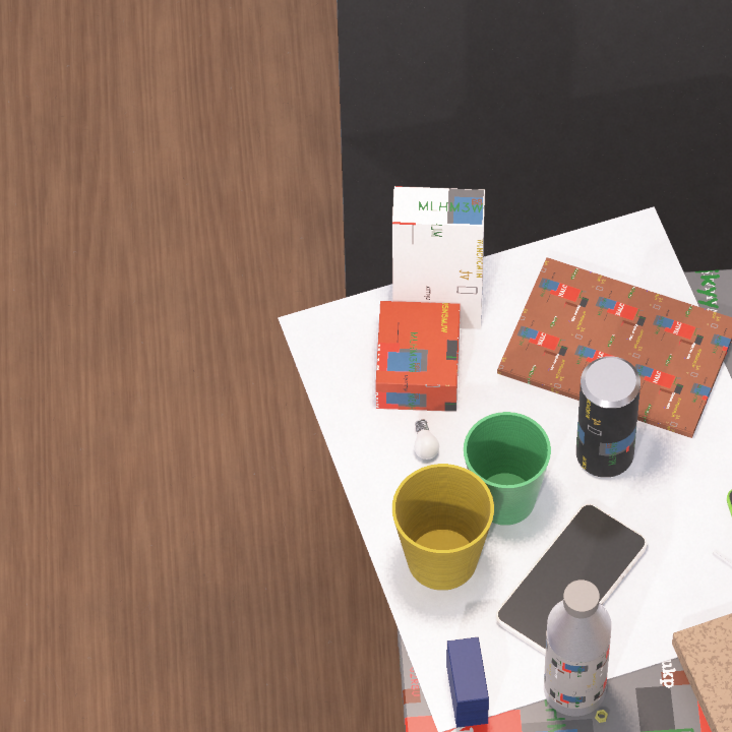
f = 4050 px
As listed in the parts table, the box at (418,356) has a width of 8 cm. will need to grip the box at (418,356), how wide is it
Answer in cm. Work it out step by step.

Actual span = 8.0 cm, as given
There's nothing to calculate: the width is 8.0 cm.
